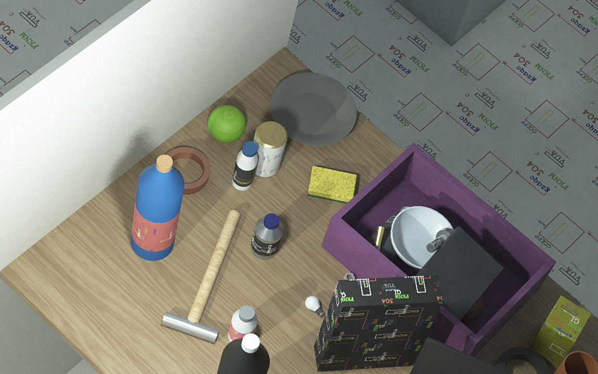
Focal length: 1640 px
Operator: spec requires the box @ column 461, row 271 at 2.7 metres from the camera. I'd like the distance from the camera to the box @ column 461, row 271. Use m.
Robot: 3.25 metres
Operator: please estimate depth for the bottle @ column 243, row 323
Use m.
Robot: 3.14 metres
